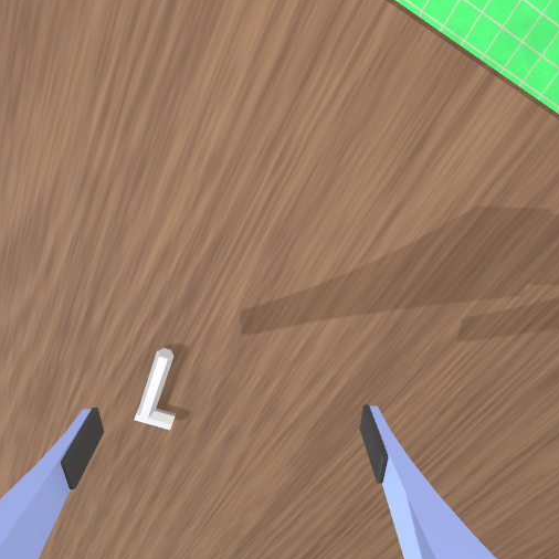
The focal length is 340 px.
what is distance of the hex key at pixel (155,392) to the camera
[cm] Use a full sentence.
The camera is separated from the hex key at pixel (155,392) by 16 cm.
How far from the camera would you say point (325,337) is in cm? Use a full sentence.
Along the camera's viewing axis, point (325,337) is 15 cm out.
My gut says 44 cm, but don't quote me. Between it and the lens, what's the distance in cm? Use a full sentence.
The z-distance from the camera to point (325,337) is 15 cm.
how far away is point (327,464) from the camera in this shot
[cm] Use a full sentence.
The camera sees point (327,464) at a depth of 19 cm.
